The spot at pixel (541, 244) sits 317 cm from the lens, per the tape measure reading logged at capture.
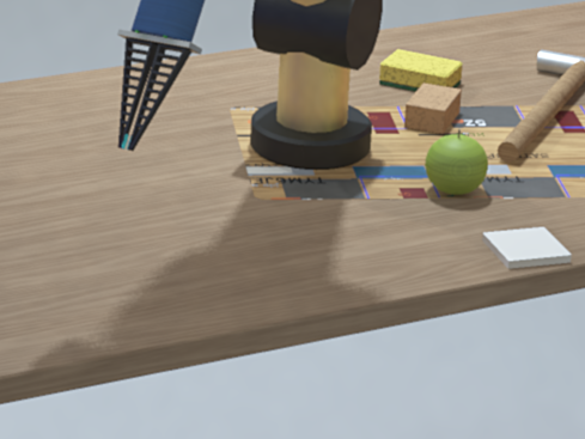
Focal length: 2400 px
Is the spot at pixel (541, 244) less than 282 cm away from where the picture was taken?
Nope.
